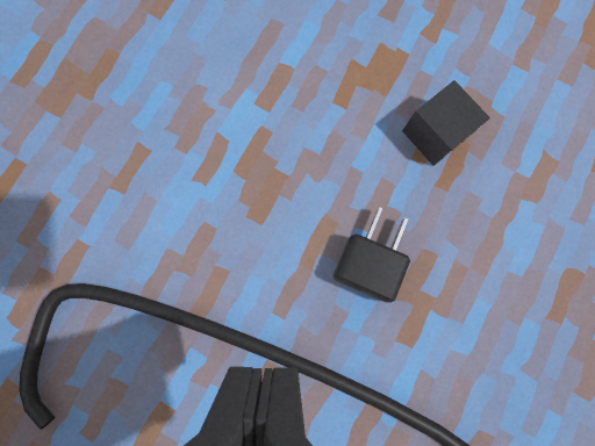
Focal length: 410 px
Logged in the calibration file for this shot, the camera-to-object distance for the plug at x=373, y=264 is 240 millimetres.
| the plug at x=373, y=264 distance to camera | 240 millimetres |
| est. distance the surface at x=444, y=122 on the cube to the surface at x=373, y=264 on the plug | 94 millimetres |
